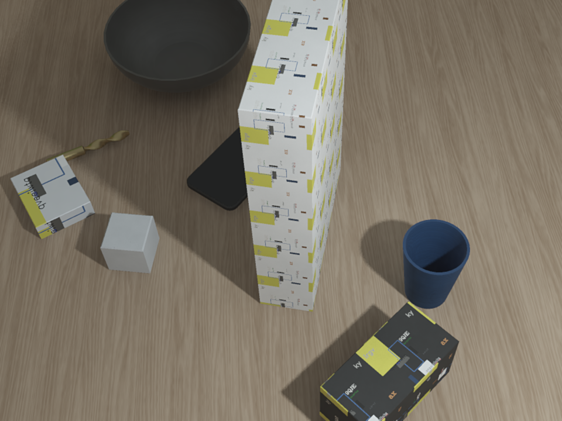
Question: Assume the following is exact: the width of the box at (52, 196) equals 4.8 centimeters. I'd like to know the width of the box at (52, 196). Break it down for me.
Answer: True size ≈ 4.8 cm (from the question)
No estimate is needed, so the answer is 4.8 cm.
